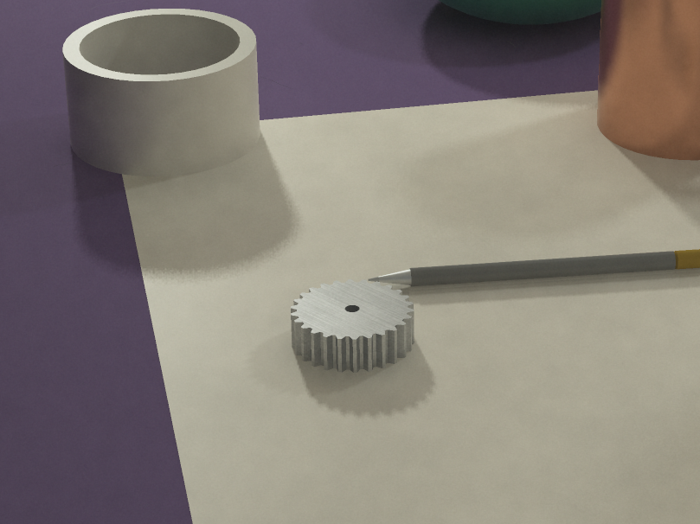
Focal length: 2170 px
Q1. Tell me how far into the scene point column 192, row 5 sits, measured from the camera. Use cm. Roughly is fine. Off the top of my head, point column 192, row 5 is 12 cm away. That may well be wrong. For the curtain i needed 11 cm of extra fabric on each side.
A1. About 120 cm.

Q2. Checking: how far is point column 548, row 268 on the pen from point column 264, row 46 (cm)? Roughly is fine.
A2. About 30 cm.

